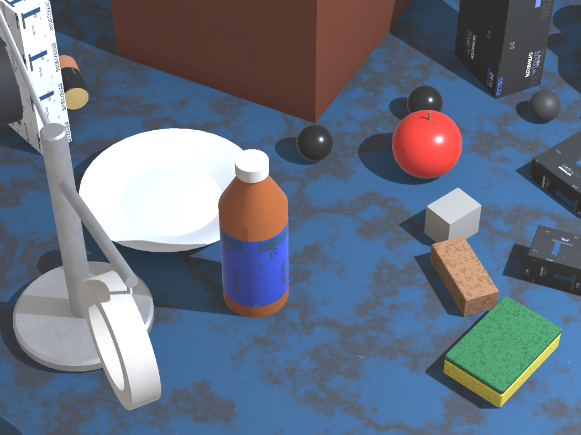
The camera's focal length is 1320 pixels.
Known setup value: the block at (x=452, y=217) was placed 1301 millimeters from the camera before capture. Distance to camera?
You said it's 1301 millimeters.
